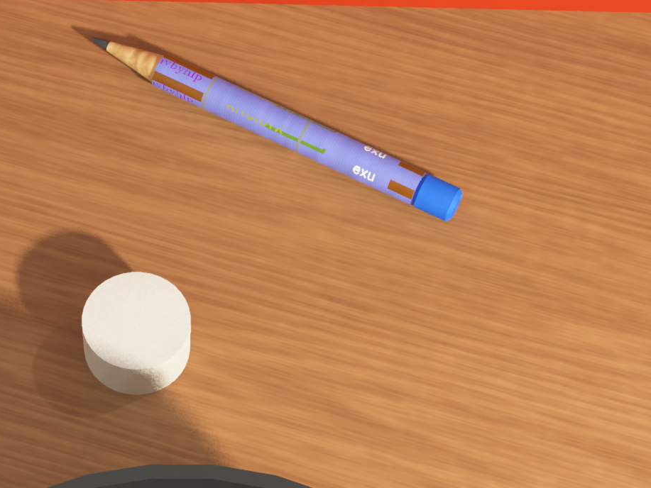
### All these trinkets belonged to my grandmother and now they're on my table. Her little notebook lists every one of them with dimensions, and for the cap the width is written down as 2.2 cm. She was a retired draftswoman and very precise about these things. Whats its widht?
2.2 cm

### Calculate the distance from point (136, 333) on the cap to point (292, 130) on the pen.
roughly 6.3 cm

